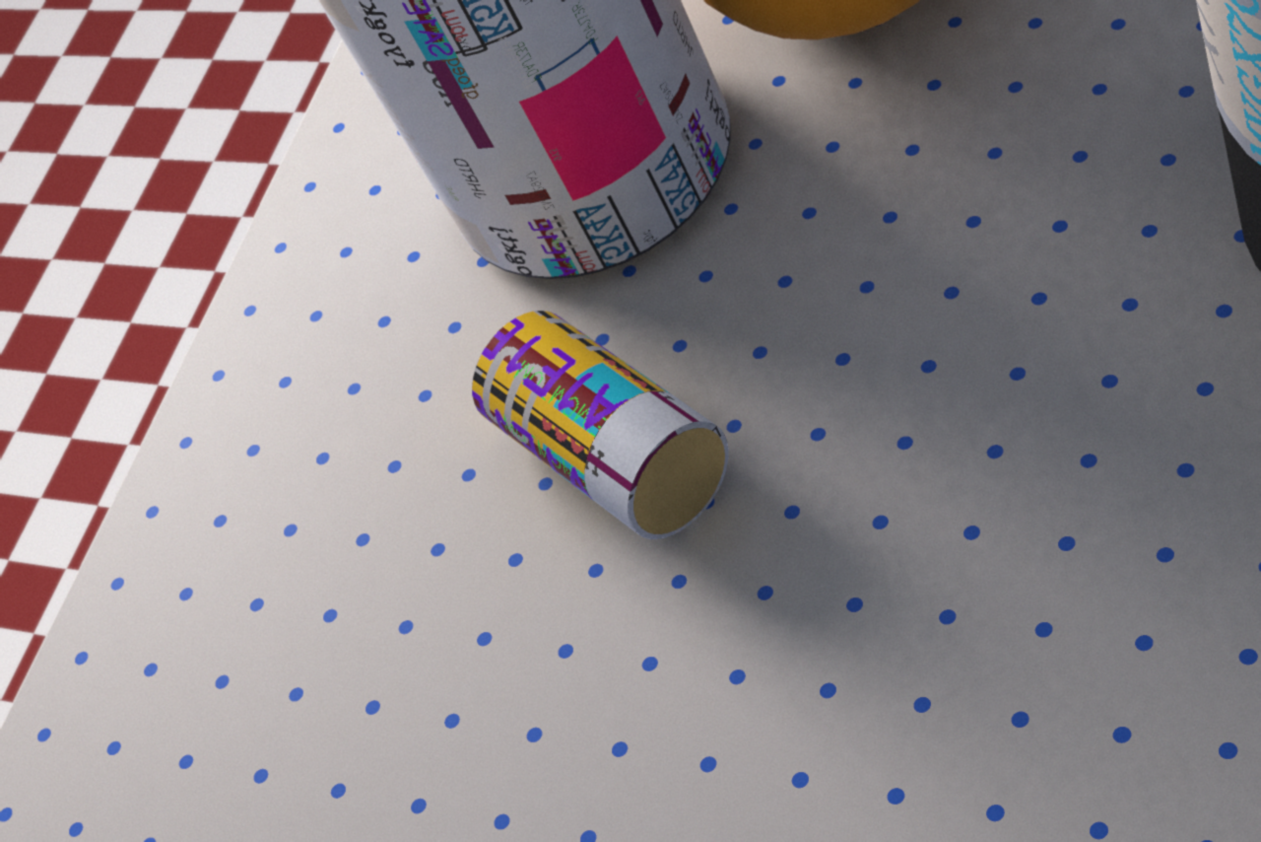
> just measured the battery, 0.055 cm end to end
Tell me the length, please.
About 0.055 m, going by the photo. Is 0.055 cm a typo?
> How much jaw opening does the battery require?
0.025 m
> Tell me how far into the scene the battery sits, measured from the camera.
0.447 m
